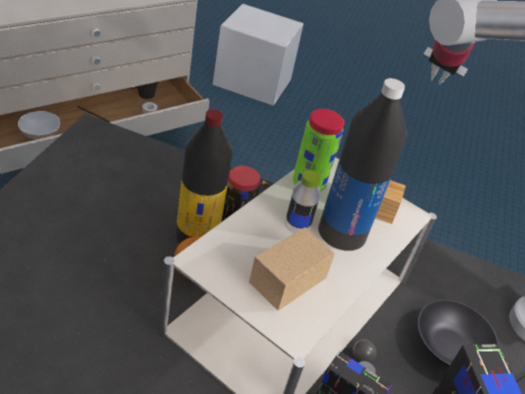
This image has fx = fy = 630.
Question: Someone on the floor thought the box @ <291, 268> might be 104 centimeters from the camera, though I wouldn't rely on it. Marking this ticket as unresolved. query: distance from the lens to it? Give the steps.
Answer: Actual size: about 12.5 cm
Edge pixels: (257, 290), (324, 244)
Size in pixels = sqrt((324 - 257)^2 + (290 - 244)^2) = 81 px
Distance from the camera = focal length * actual size / size in pixels = 630 * 12.5 / 81 = 97.2 cm
